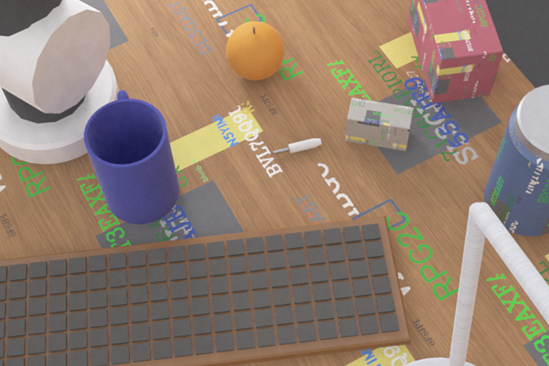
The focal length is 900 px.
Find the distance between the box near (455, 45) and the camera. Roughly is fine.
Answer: 91 cm
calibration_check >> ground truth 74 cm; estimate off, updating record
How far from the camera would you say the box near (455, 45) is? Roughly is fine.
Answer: 74 cm
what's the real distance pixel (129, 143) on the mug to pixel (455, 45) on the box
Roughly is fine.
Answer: 28 cm
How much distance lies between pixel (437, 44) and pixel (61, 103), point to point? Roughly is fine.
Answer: 31 cm
